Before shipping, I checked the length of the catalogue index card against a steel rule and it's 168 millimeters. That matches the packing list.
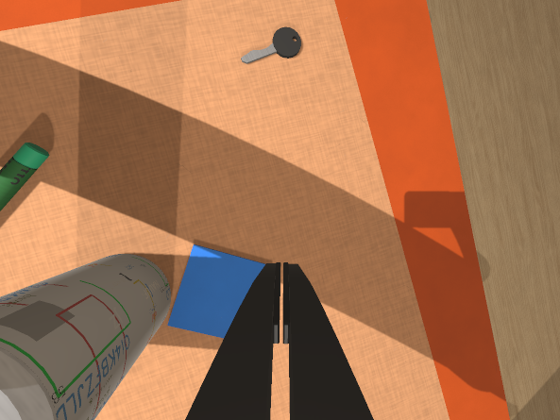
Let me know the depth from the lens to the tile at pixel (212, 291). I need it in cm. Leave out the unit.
19.6
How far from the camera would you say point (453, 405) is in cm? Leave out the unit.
22.9
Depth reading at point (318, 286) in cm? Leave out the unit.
20.9
